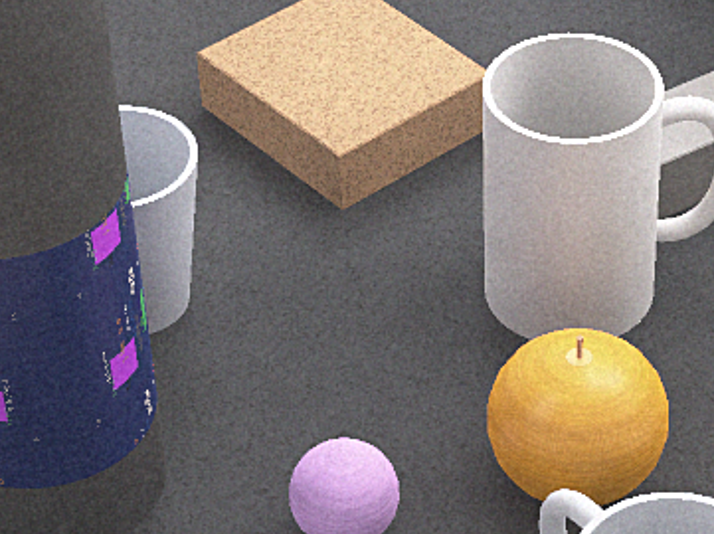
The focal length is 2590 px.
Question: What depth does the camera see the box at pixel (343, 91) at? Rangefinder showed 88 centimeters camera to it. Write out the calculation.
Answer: Depth ≈ 88.0 cm (given)
No estimate is needed, so the answer is 88.0 cm.
